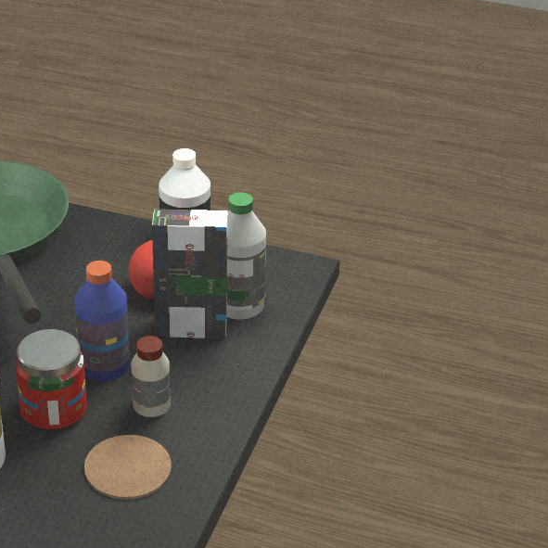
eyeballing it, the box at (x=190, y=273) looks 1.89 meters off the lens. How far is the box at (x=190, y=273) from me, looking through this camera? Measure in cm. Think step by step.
True span ~ 9.0 cm
Endpoints: (153, 273), (226, 273)
Span in the image = 226 - 153 = 73 px
Focal length ~ 1390 px
Depth = focal length * true span / span in the image = 1390 * 9.0 / 73 = 171.4 cm
